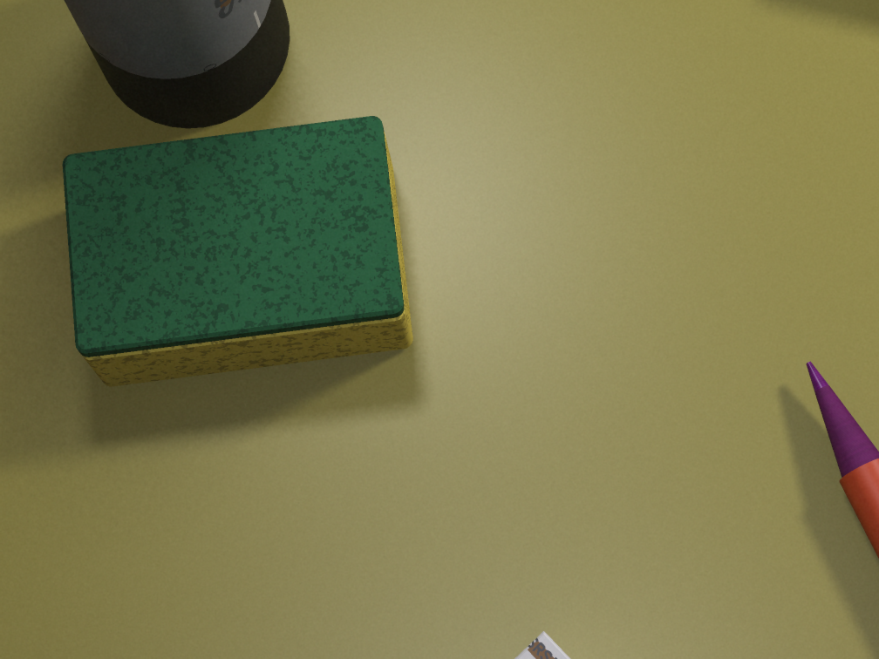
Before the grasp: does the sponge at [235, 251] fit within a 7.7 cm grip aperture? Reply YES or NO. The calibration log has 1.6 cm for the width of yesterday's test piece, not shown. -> NO
